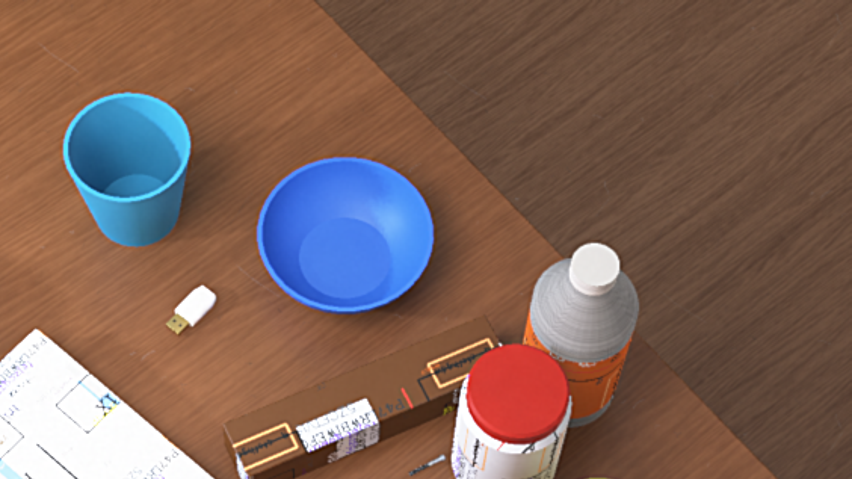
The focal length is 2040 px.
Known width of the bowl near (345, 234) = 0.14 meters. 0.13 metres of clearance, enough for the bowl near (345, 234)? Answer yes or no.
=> no
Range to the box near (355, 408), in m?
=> 1.58 metres
